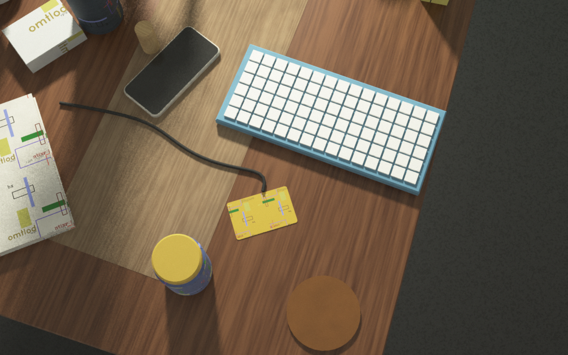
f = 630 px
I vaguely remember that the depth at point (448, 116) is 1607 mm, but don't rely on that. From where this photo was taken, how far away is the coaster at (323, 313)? about 817 mm
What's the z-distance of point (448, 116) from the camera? about 1820 mm
